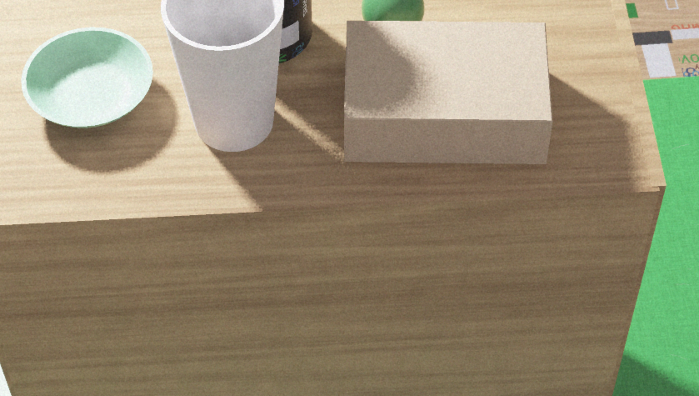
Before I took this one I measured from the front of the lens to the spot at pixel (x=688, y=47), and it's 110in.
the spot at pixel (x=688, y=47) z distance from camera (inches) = 110
